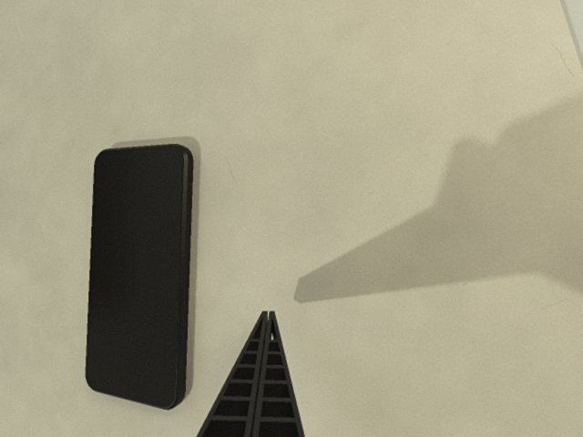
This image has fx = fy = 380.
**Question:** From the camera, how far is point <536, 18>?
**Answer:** About 0.15 m

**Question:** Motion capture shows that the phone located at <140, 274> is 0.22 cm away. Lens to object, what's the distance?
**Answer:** I think there's been a mix-up: it looks like 0.22 m, not 0.22 cm.

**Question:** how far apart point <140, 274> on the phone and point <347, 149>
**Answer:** About 0.14 m

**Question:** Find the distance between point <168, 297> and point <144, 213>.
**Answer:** About 0.05 m

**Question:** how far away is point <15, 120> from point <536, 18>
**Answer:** About 0.33 m

